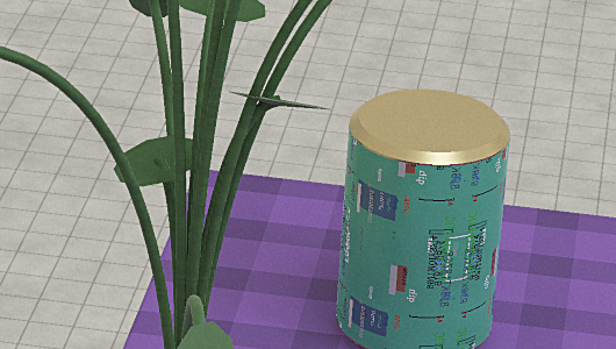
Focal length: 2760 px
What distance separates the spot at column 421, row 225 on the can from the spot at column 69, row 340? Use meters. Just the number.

1.76

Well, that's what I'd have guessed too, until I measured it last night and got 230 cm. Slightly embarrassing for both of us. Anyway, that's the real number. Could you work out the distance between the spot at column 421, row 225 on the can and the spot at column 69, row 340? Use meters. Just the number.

2.3

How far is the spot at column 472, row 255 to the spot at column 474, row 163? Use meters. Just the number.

0.06

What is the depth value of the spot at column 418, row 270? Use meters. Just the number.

1.64

